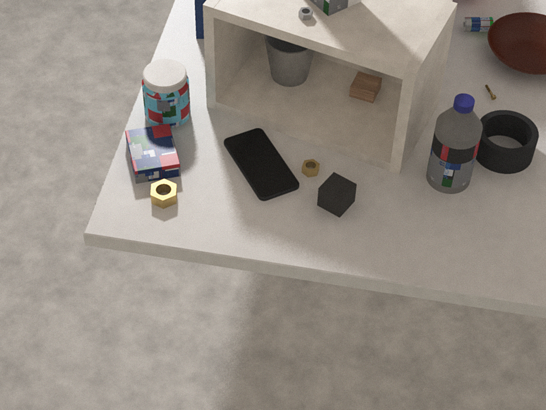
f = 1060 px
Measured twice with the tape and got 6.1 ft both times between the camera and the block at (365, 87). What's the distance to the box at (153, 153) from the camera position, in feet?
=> 5.8 ft
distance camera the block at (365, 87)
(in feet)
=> 6.1 ft
